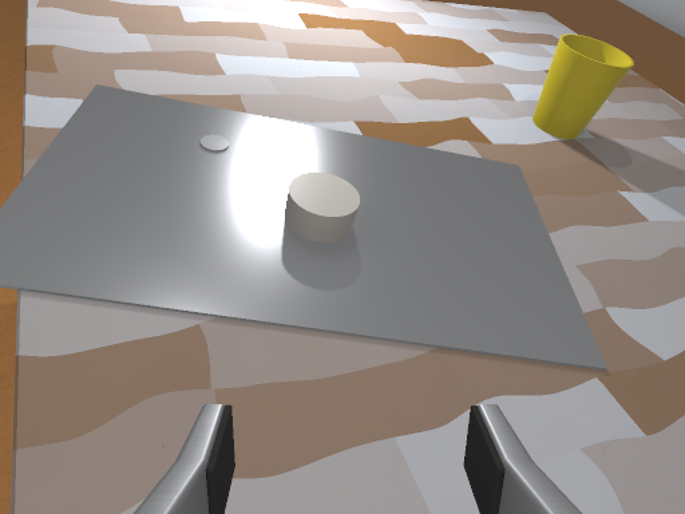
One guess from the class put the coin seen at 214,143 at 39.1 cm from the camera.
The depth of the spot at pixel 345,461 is 29.3 cm.
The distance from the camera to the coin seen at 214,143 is 48.2 cm.
